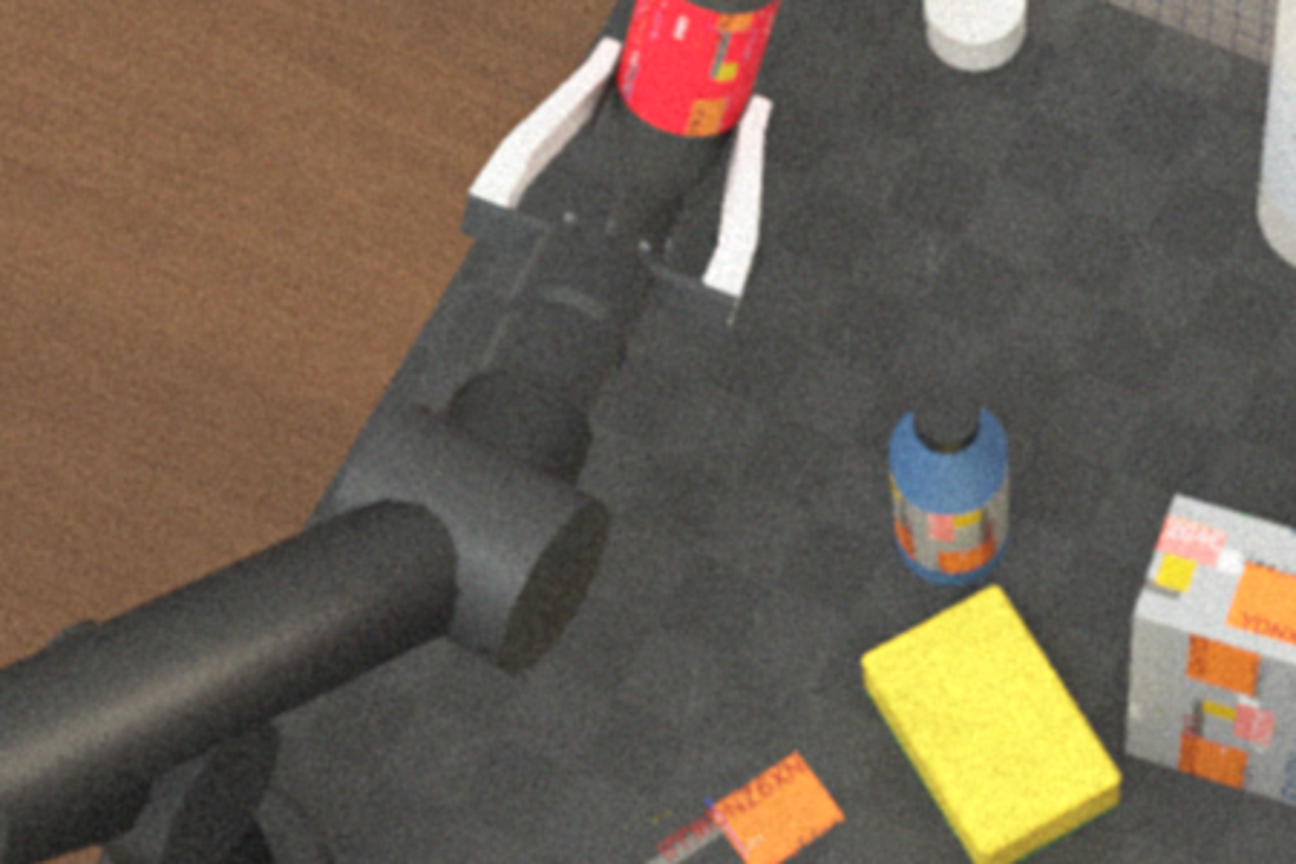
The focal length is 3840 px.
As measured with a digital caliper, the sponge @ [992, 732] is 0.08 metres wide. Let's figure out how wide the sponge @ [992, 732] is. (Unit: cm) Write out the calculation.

Physical size ~ 8.0 cm (as stated)
So the width is 8.0 cm.
